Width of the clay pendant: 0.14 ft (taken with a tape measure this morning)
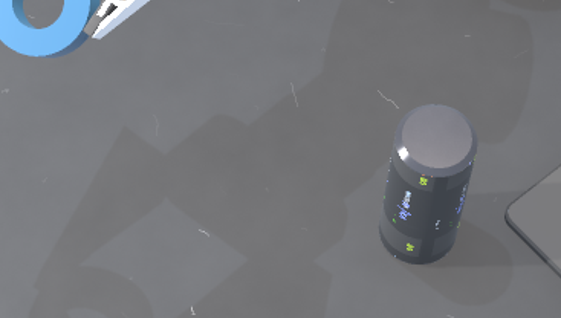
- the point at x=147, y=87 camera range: 6 ft
